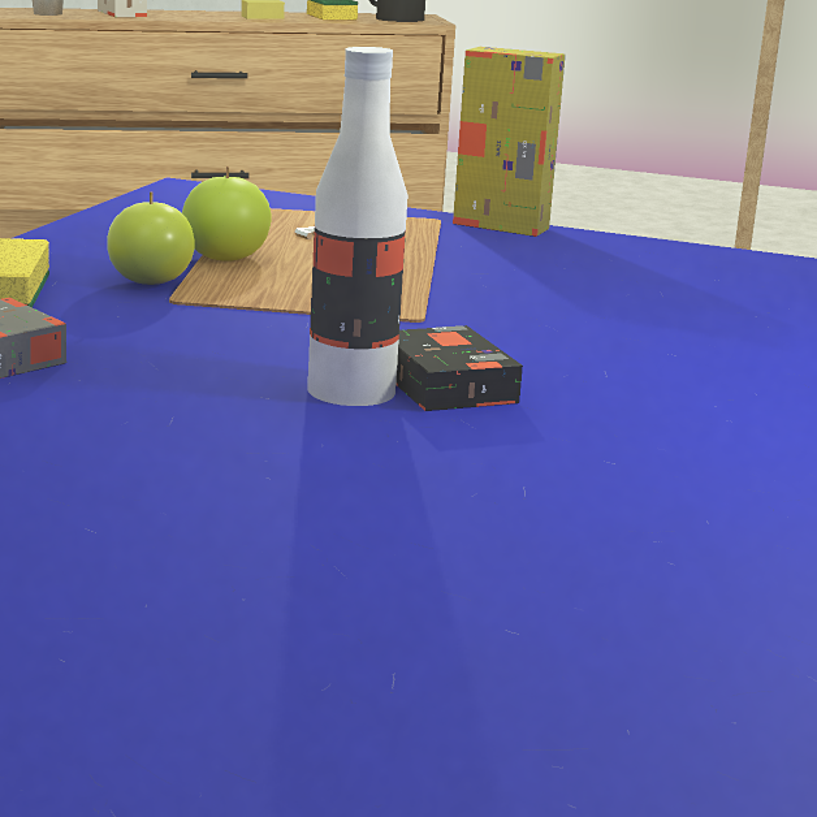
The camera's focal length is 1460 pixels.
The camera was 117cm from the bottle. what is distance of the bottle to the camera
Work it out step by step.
Depth ≈ 117.0 cm (as stated)
There's nothing to calculate: the depth is 117.0 cm.
